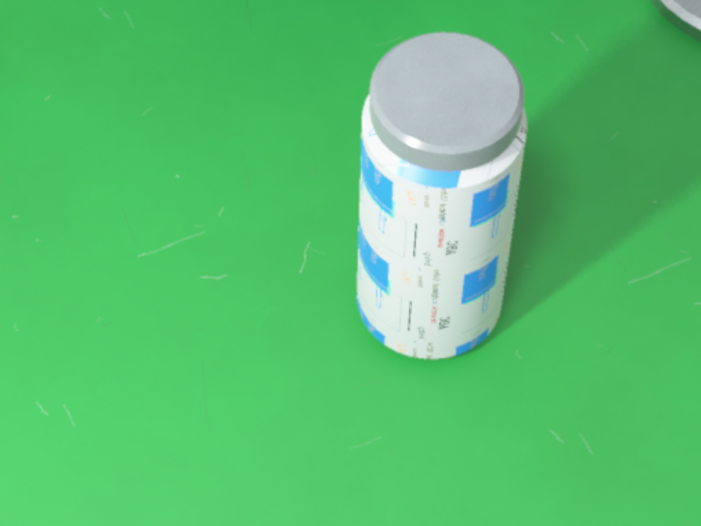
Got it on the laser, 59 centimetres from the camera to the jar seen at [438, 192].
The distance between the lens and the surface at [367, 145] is 59.8 centimetres.
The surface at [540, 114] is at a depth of 73.4 centimetres.
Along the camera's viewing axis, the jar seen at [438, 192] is 59 centimetres out.
